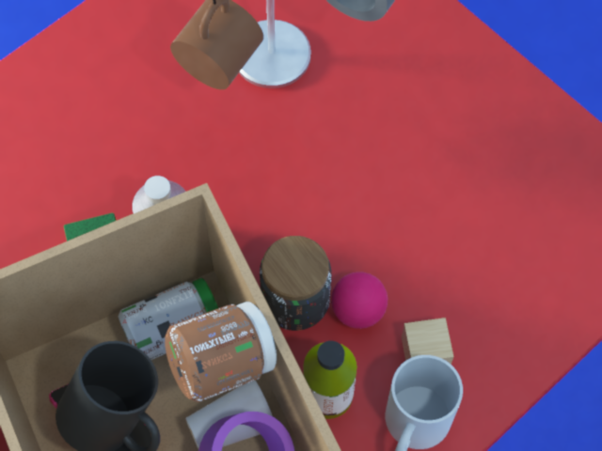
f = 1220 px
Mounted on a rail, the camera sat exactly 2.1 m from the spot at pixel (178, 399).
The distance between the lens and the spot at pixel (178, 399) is 2.1 m.
